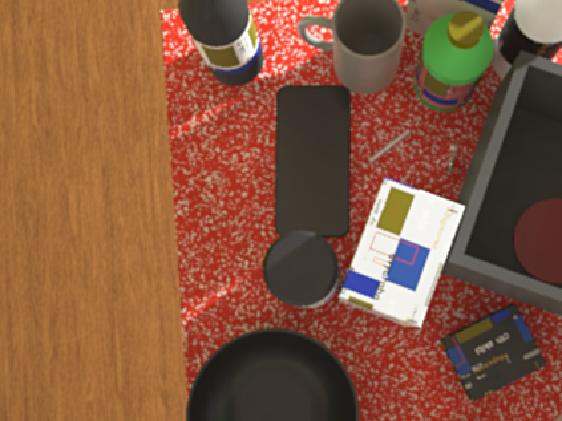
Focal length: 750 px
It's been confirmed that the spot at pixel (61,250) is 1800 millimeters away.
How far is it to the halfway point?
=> 900 millimeters
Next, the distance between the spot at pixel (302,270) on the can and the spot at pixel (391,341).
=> 168 millimeters
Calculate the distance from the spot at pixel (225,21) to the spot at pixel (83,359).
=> 1258 millimeters
